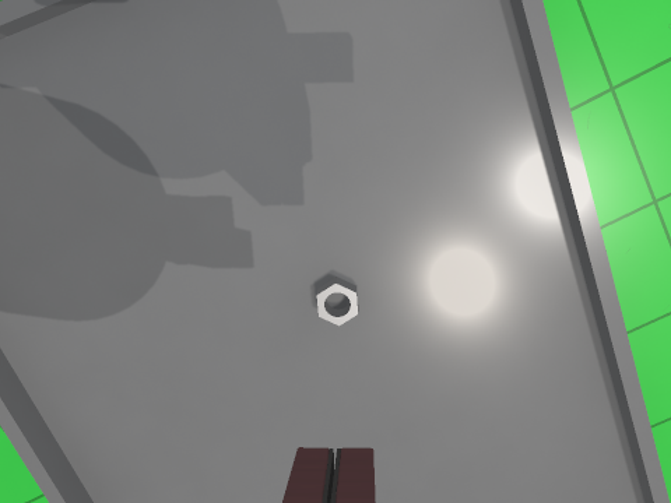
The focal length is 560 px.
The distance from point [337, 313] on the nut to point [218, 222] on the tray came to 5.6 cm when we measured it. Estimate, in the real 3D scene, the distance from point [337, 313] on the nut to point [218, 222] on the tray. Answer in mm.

56

